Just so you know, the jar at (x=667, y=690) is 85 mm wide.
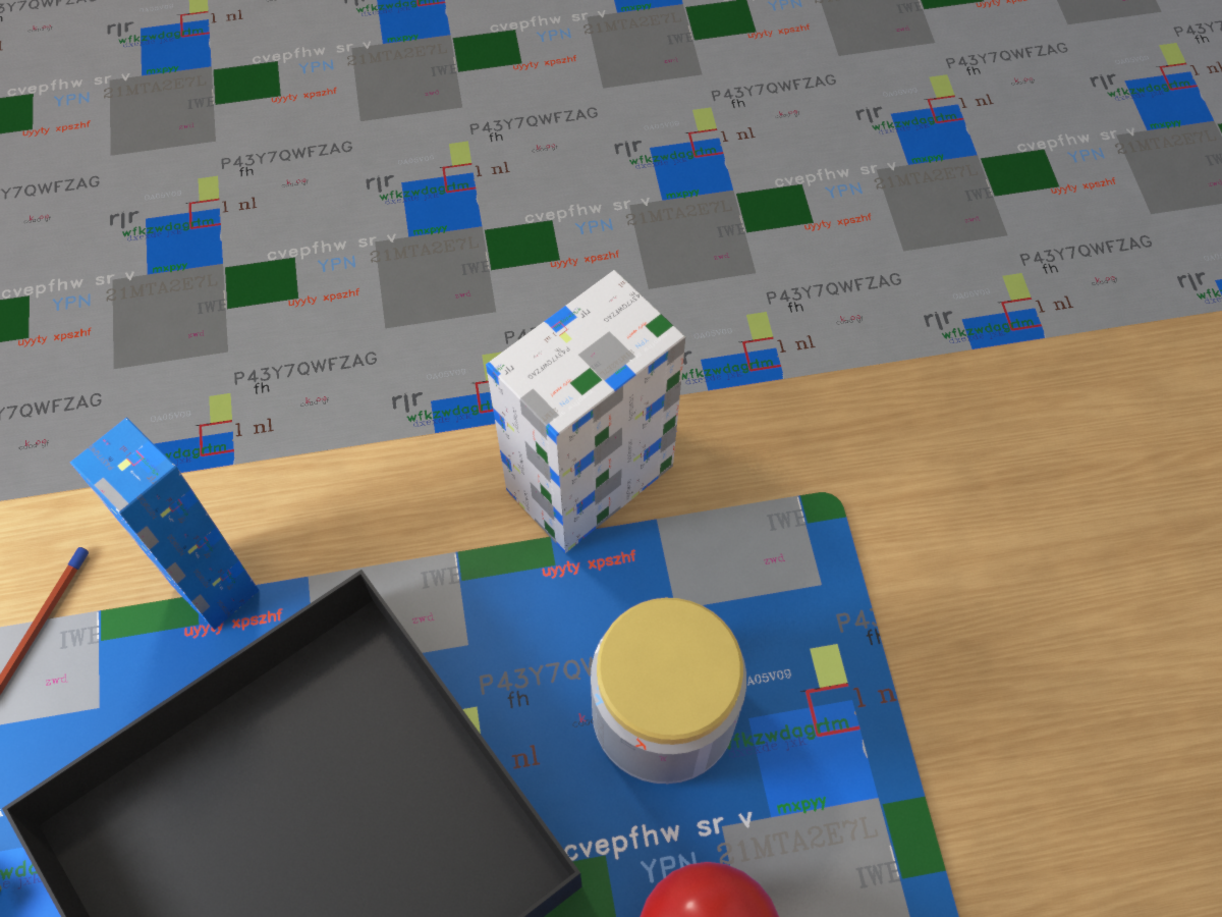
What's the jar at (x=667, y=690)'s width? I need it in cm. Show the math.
True size ≈ 8.5 cm (given)
So the width is 8.5 cm.
